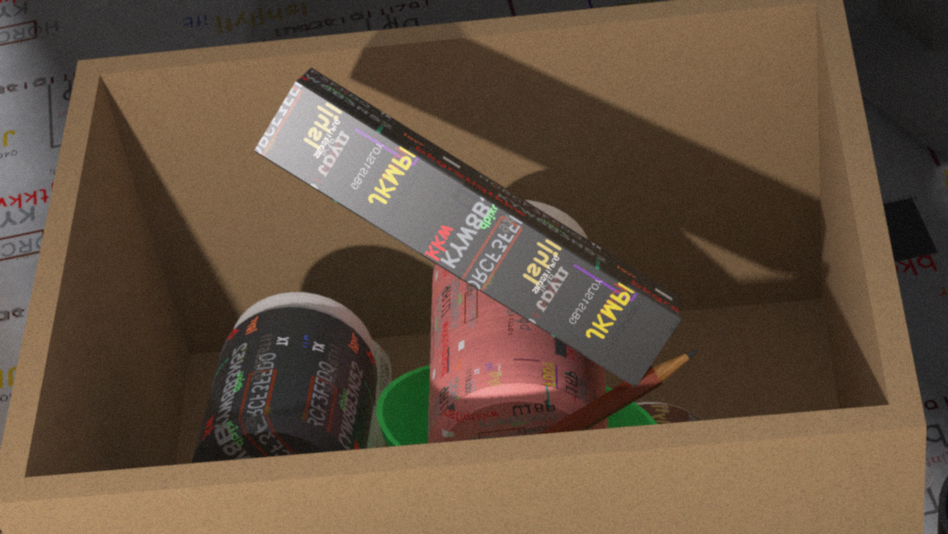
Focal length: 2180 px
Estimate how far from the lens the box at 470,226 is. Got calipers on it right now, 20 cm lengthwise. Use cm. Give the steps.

Physical size = 20.0 cm, as given
Edges: (280, 107), (663, 345)
Size in the image = √((663 − 280)² + (345 − 107)²) = 451 px
Distance from the camera = focal length × physical size ÷ size in the image = 2180 × 20.0 ÷ 451 = 96.7 cm
